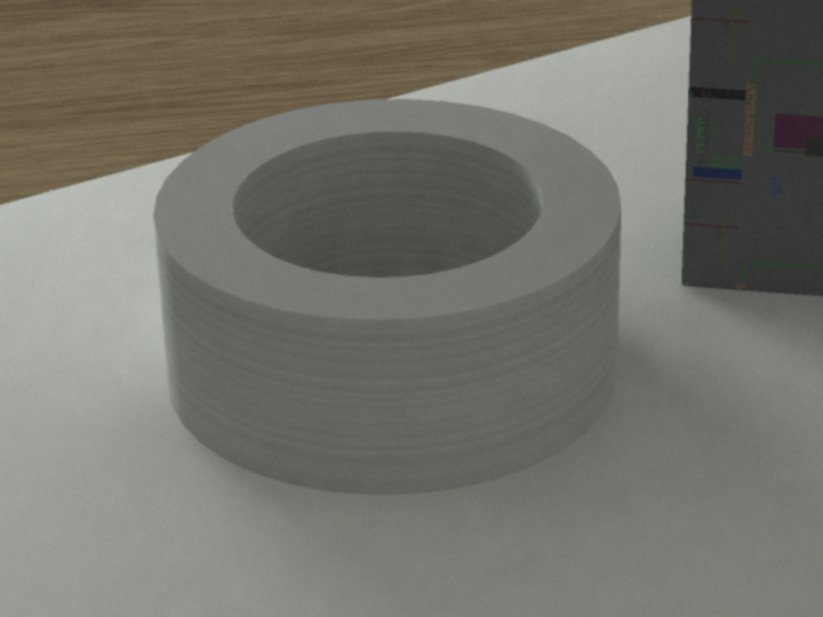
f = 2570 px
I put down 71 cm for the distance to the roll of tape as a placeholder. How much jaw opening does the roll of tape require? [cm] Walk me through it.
Depth ≈ 62.2 cm
Endpoints: (160, 296), (619, 296)
Span in pixels = 619 - 160 = 459 px
True span = depth · span in pixels / focal length = 62.2 · 459 / 2570 = 11.1 cm
